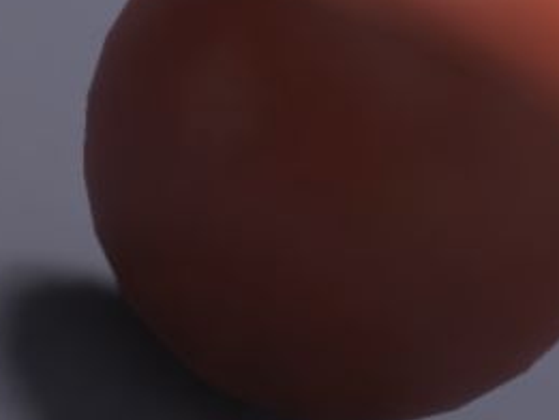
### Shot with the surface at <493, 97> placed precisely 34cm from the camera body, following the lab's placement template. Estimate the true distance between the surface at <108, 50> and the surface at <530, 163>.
~3.5cm

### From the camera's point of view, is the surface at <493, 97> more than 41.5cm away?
no

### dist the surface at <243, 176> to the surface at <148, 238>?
~1.1cm

